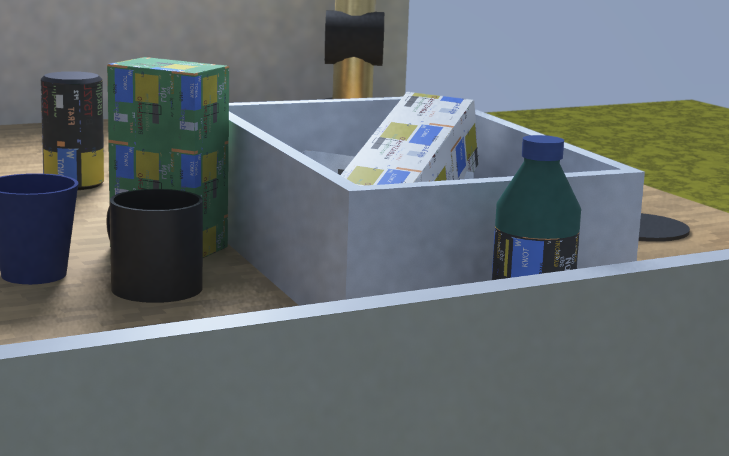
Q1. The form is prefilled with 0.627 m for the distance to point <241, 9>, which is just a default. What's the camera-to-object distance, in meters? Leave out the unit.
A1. 1.916

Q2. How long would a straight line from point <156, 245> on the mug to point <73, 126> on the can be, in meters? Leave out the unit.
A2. 0.4

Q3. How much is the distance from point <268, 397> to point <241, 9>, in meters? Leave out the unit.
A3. 1.249

